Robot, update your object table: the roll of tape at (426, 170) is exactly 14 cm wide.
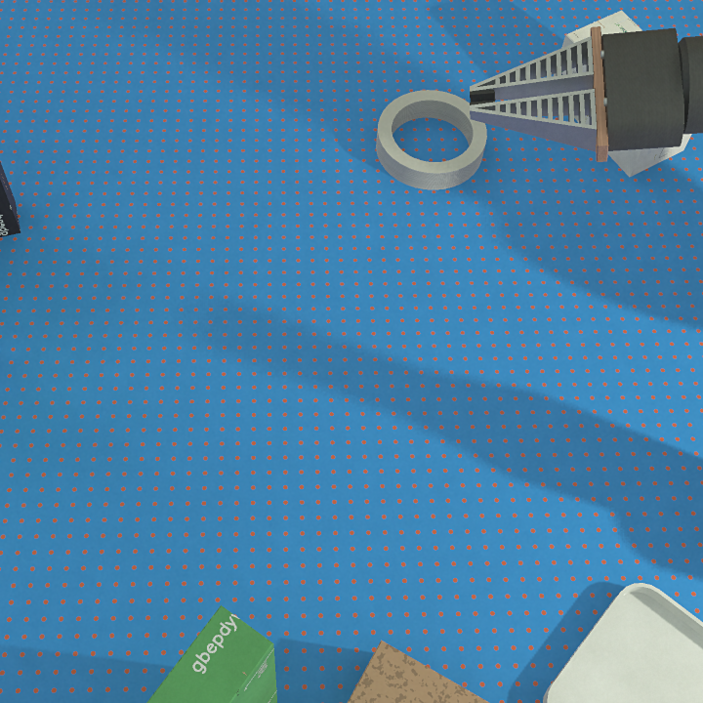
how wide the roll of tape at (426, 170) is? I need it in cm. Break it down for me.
Actual size ~ 14.0 cm (your figure)
So the width is 14.0 cm.
